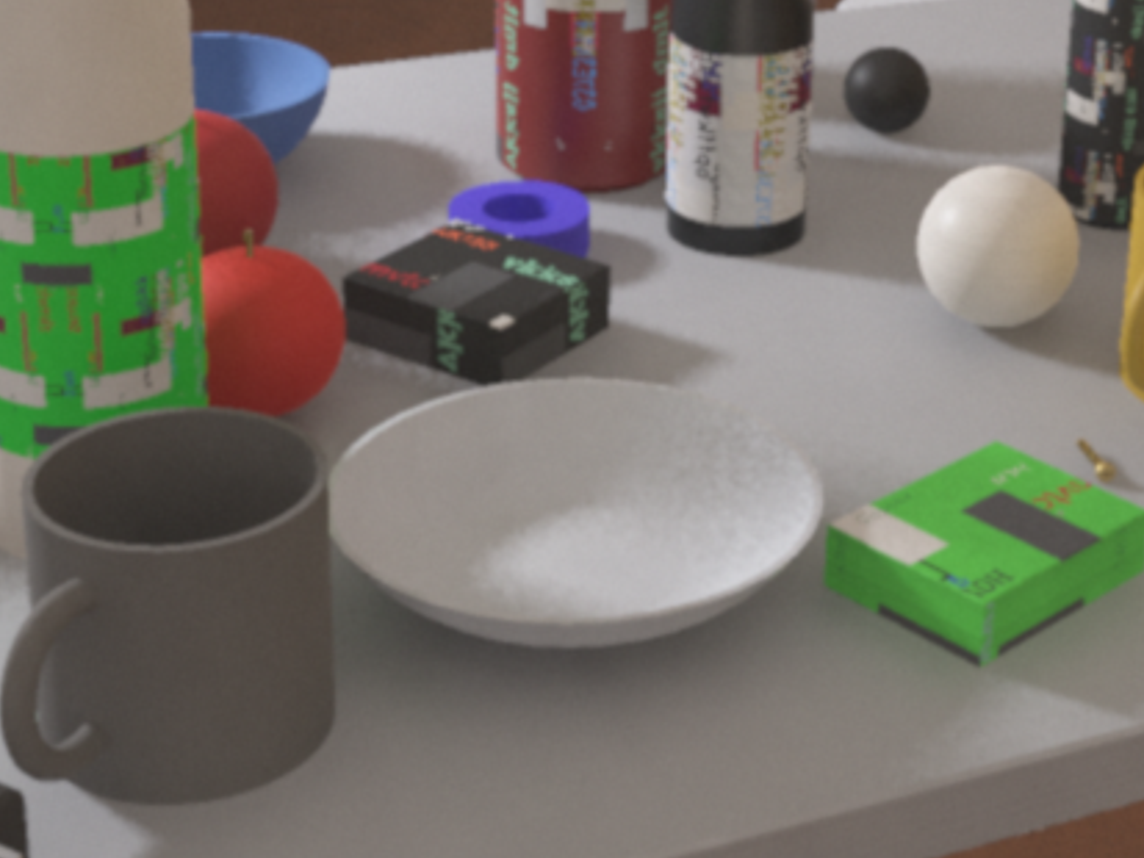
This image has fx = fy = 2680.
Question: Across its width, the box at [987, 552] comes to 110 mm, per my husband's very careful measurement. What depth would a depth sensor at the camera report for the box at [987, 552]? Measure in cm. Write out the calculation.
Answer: Physical span ≈ 11.0 cm (from the question)
Opposite edges: (872, 611), (1110, 492)
Span in pixels = √((1110 - 872)² + (611 - 492)²) = 266 px
Depth = focal length × physical span / span in pixels = 2680 × 11.0 / 266 = 110.8 cm
